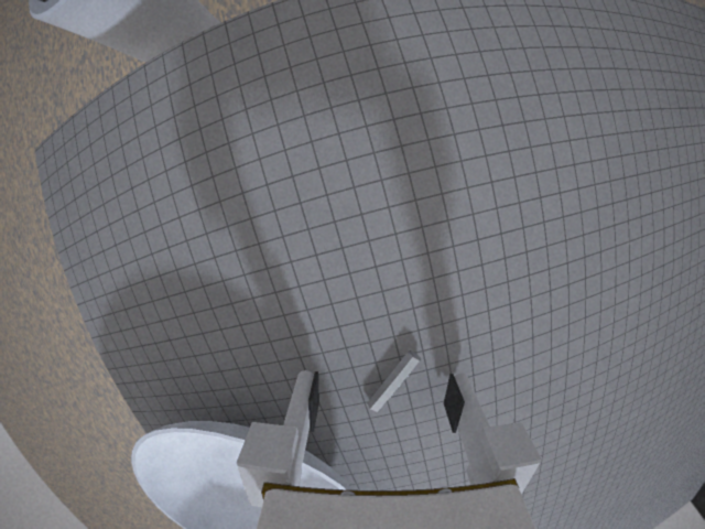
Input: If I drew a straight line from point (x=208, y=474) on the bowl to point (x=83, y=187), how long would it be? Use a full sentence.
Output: Between point (x=208, y=474) on the bowl and point (x=83, y=187), the distance is 22.9 centimeters.
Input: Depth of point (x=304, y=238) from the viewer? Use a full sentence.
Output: In camera coordinates, point (x=304, y=238) has a depth of 15.6 centimeters.
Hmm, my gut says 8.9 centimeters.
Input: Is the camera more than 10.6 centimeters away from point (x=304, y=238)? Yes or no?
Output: yes
